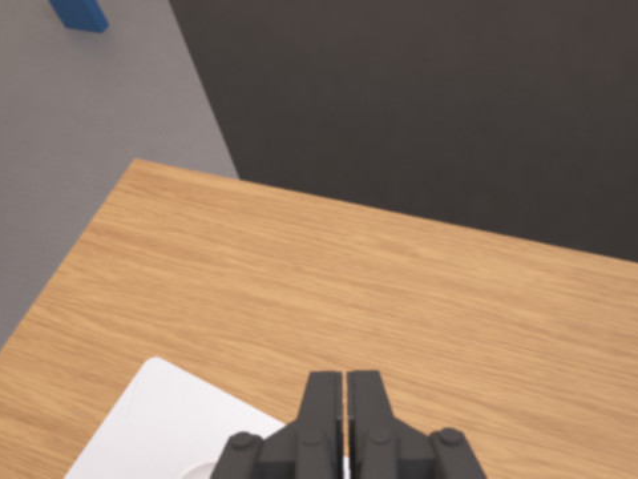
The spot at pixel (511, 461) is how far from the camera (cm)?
36.4 cm

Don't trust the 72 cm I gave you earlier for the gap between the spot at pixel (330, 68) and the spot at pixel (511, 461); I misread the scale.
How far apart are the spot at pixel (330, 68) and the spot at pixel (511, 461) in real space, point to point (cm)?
49.3 cm

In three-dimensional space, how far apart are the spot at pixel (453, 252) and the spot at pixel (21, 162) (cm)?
175.8 cm

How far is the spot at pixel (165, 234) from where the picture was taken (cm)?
52.1 cm

